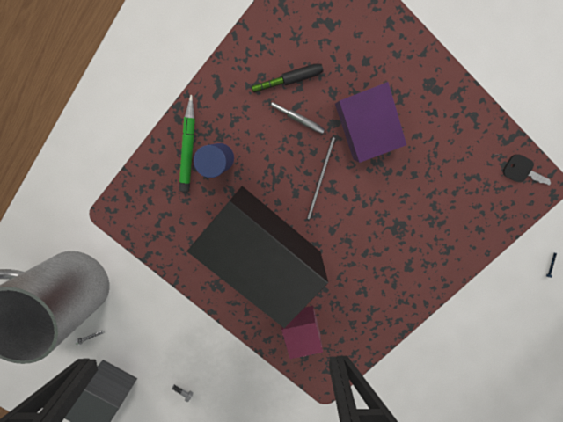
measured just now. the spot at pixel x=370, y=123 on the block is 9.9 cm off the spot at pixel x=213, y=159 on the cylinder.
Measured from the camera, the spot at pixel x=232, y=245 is 19.9 cm away.
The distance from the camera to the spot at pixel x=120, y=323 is 27.4 cm.
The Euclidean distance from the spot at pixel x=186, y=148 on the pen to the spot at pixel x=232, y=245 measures 8 cm.
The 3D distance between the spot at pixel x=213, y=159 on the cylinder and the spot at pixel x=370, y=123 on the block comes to 9.9 cm.
